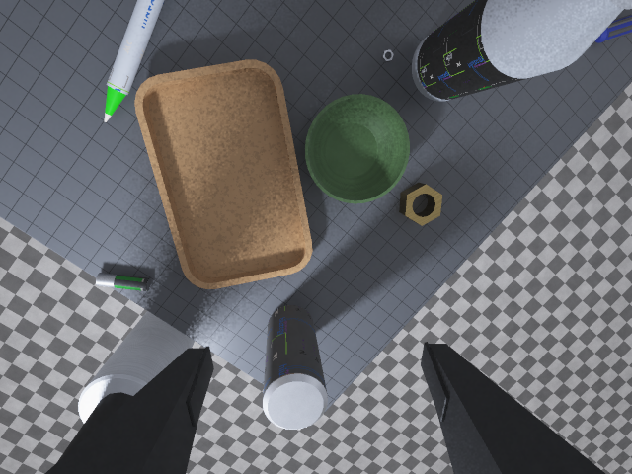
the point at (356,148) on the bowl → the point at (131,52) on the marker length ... 22.4 cm
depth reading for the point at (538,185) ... 125.7 cm
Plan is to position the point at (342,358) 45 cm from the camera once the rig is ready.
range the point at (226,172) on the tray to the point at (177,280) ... 13.2 cm
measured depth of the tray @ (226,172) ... 35.9 cm
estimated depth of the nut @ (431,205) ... 38.1 cm
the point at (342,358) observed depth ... 43 cm
